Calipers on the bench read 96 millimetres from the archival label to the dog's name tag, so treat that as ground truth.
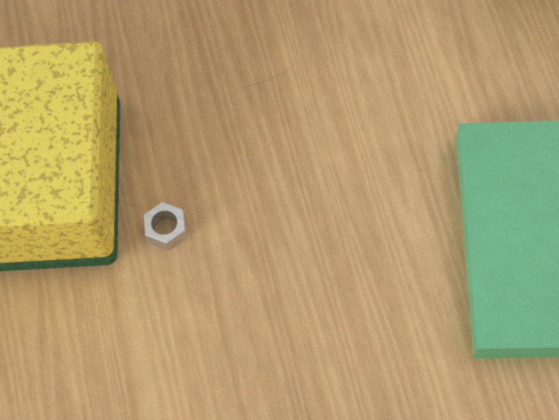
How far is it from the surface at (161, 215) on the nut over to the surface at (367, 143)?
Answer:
74 millimetres.
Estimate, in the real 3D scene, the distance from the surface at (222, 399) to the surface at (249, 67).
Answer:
119 millimetres.
